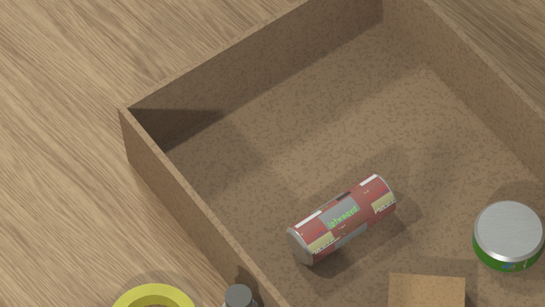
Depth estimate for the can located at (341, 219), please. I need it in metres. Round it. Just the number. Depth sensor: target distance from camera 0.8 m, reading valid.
0.8
